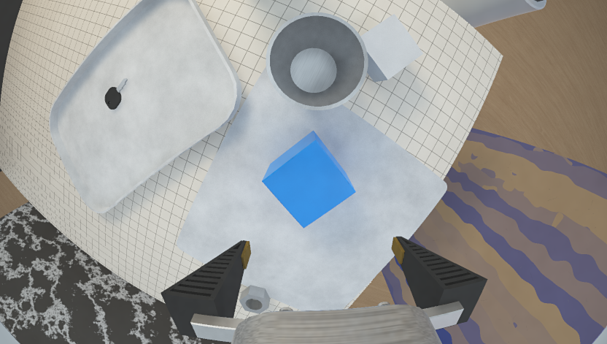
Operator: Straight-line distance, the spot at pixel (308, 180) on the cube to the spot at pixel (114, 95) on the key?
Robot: Looks like 27.1 cm.
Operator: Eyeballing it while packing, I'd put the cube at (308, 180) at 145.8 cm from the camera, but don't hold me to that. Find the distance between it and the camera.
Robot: It's about 22.3 cm away.
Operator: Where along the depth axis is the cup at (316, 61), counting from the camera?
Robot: I'd estimate 24.5 cm.
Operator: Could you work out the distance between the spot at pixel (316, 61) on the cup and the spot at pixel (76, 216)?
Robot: Looks like 46.8 cm.
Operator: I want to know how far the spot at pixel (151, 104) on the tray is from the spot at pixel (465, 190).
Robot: I'd say 79.6 cm.
